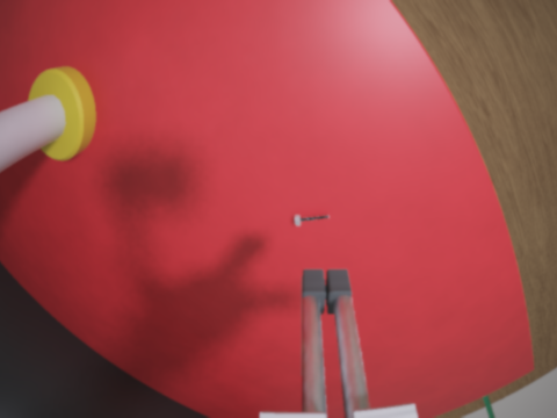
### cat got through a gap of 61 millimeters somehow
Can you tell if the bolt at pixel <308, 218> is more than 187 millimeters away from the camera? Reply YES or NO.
YES

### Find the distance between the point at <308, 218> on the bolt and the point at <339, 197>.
~31 millimeters

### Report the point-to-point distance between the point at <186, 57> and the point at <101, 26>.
~93 millimeters

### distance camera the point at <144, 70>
~194 millimeters

